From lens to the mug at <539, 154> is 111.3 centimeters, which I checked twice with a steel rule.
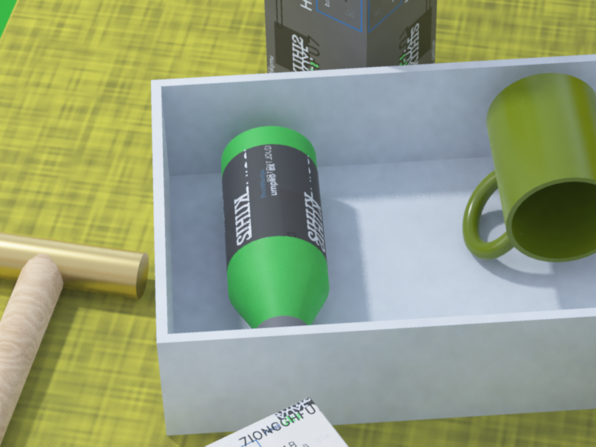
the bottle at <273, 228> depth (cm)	111.4
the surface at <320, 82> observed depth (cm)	117.8
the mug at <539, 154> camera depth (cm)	111.3
